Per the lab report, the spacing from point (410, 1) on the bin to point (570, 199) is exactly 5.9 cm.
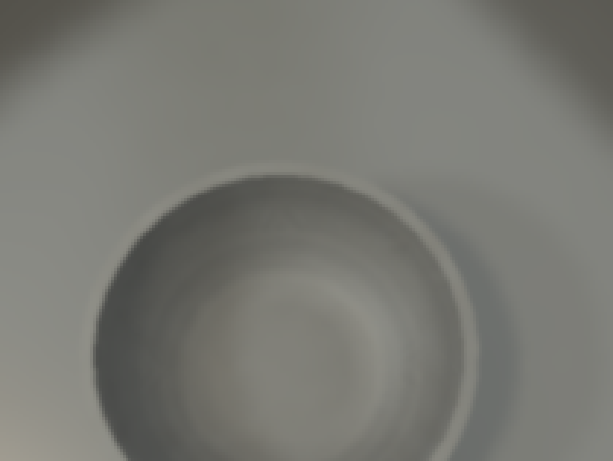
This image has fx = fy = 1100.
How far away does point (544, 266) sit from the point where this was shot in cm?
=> ~23.7 cm
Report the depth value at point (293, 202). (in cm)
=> ~22.4 cm
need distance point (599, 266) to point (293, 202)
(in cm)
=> ~6.9 cm
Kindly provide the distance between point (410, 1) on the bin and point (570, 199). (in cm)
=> 5.9 cm
